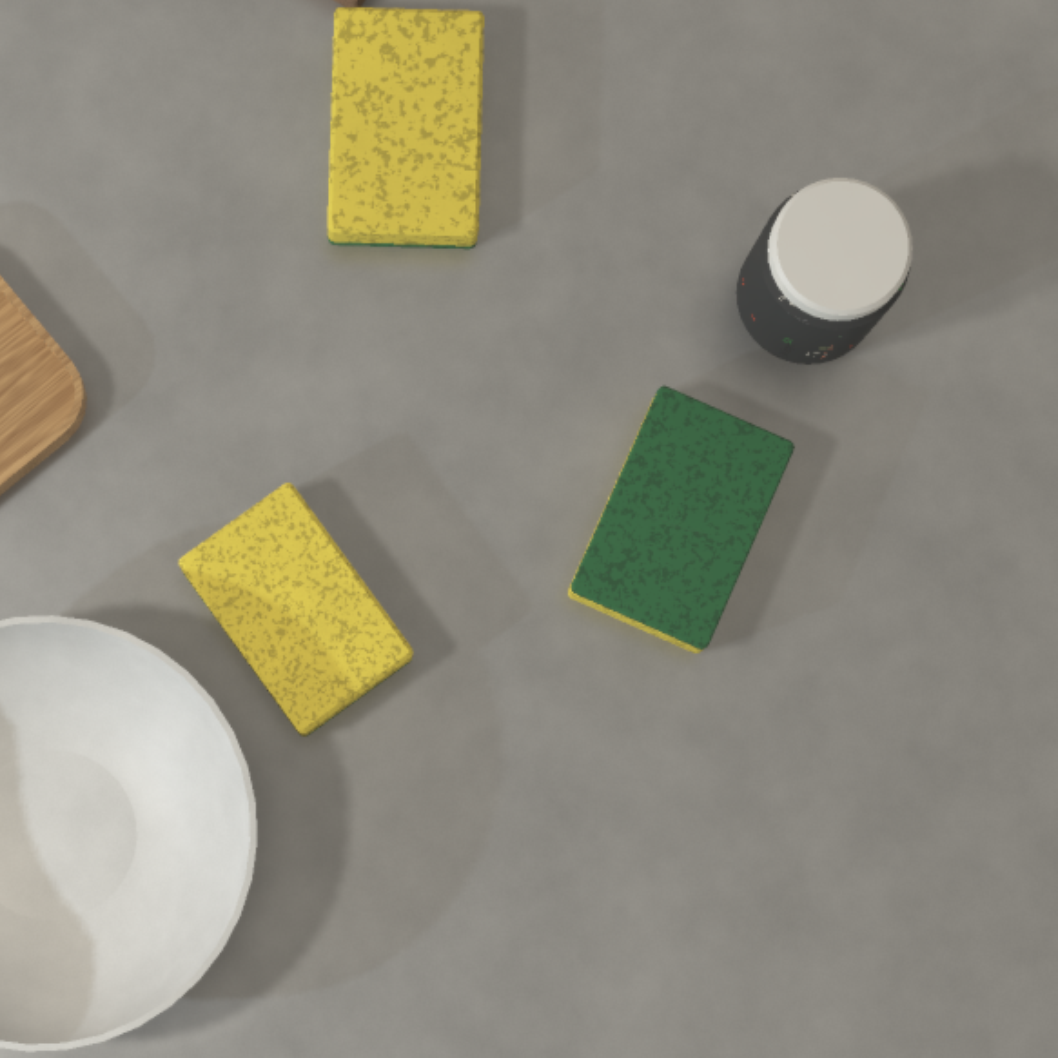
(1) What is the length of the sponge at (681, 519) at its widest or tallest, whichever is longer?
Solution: approximately 0.1 meters
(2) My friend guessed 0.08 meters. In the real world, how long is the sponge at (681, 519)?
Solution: approximately 0.1 meters
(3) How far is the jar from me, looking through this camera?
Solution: approximately 1.28 meters
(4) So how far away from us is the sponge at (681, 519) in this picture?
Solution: approximately 1.35 meters
